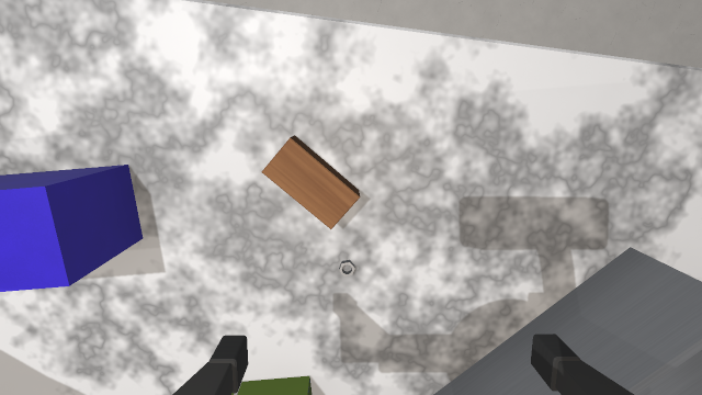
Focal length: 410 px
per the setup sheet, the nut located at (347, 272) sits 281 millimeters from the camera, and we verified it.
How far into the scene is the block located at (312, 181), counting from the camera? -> approximately 245 millimeters
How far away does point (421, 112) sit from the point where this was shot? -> approximately 261 millimeters
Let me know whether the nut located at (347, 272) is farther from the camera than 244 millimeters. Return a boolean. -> true
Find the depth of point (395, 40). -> approximately 252 millimeters
